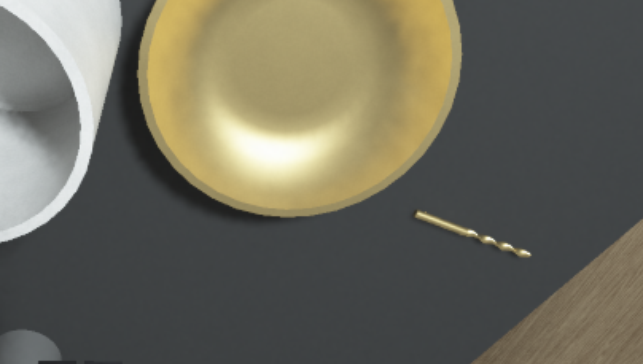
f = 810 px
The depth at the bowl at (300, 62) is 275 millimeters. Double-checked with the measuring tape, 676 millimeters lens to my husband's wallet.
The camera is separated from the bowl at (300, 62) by 275 millimeters.
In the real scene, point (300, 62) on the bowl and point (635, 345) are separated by 1395 millimeters, point to point.
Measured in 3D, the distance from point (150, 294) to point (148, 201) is 43 millimeters.
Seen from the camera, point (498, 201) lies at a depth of 316 millimeters.
